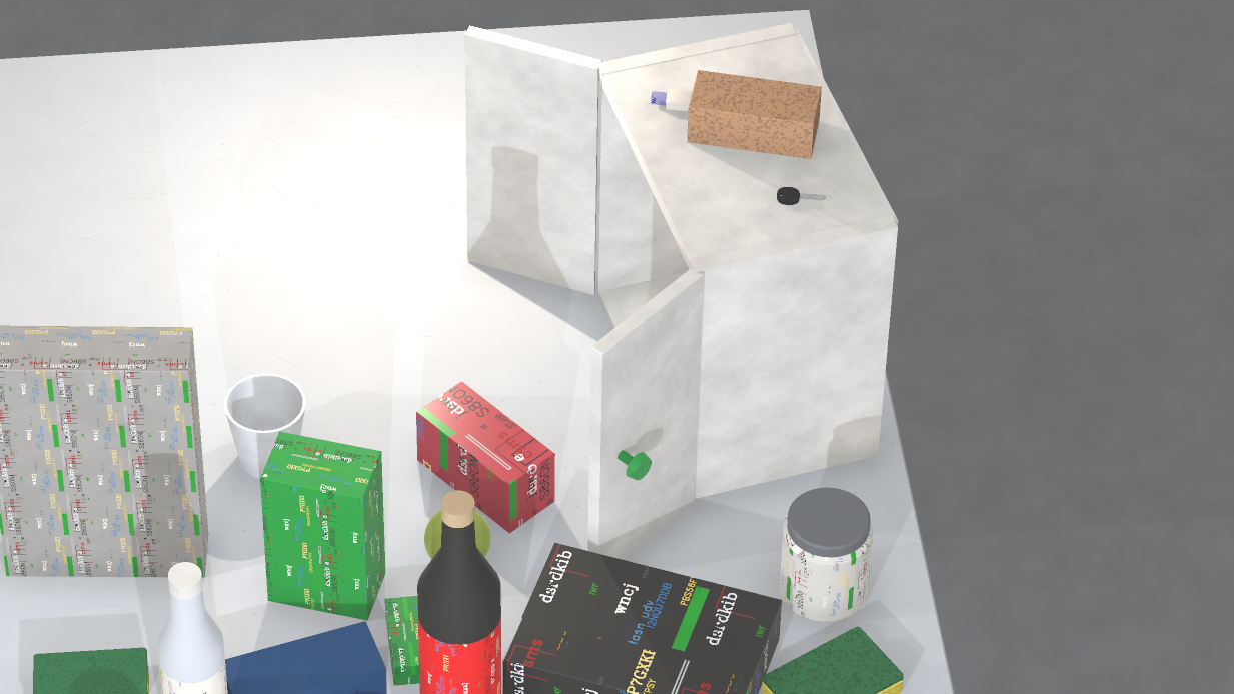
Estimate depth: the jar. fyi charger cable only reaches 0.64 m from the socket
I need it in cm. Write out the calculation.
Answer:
Real size ≈ 8.3 cm
Edges: (782, 551), (870, 557)
Size in the image = √((870 - 782)² + (557 - 551)²) = 88 px
Focal length ≈ 4350 px
Distance from the camera = focal length · real size / size in the image = 4350 · 8.3 / 88 = 410.3 cm
